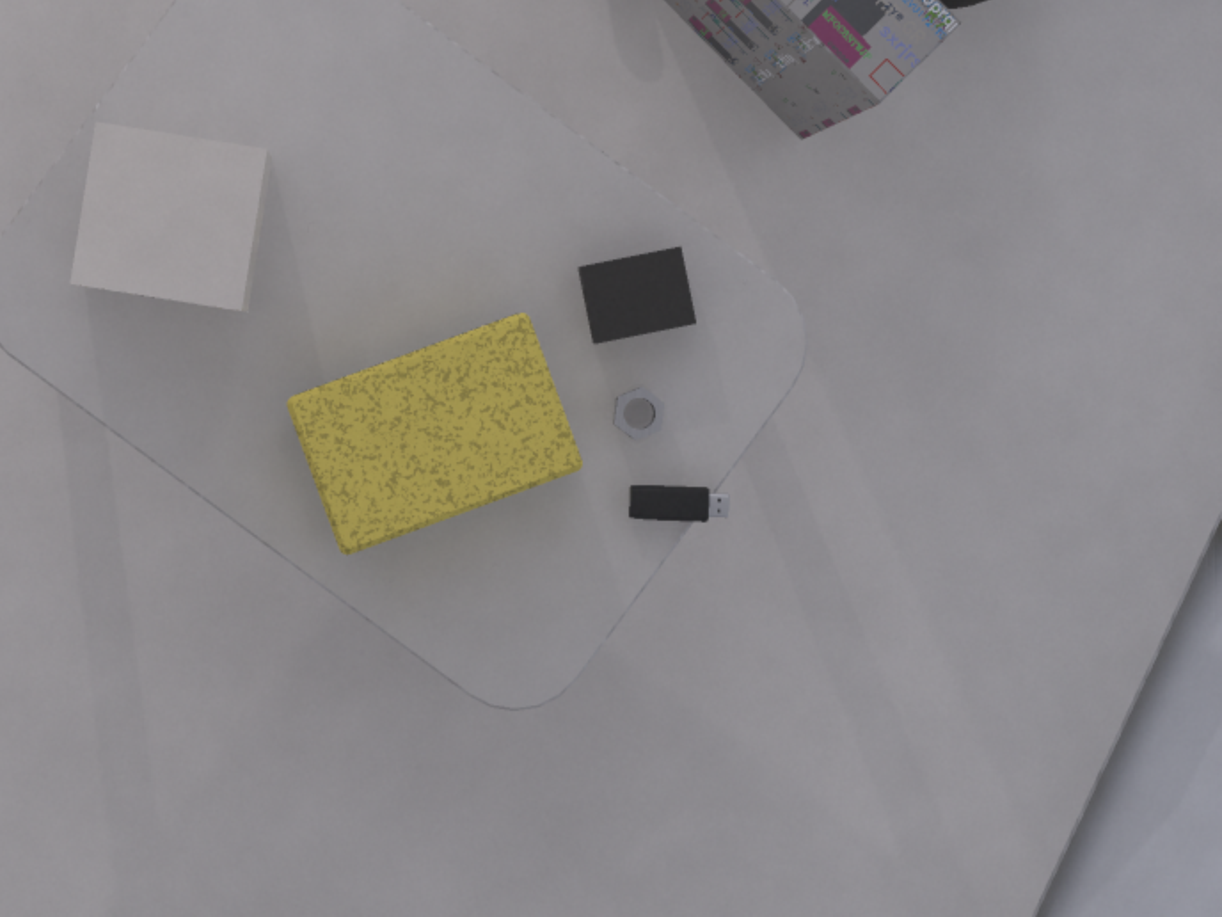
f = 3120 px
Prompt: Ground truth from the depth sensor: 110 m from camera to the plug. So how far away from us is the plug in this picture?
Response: It looks closer to 106.4cm, so I'd double-check that 110 m.

